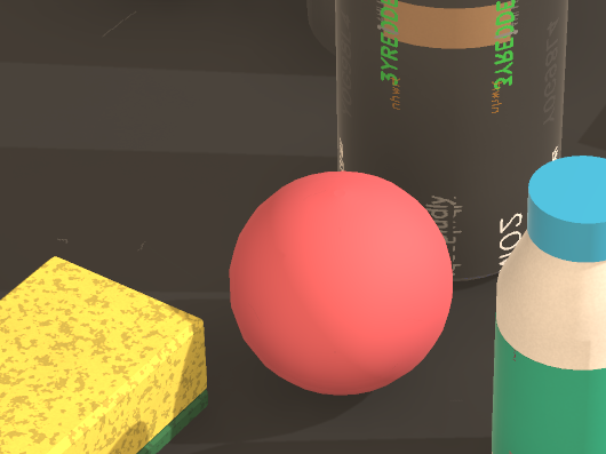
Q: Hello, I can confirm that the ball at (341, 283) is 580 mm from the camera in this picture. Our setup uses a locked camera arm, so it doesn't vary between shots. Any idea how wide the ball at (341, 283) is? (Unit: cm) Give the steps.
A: Distance from the camera ≈ 58.0 cm (your figure)
Edge pixels: (230, 283), (452, 283)
Size in pixels = 452 − 230 = 222 px
Focal length ≈ 2700 px
True size = distance from the camera × size in pixels ÷ focal length = 58.0 × 222 ÷ 2700 = 4.8 cm
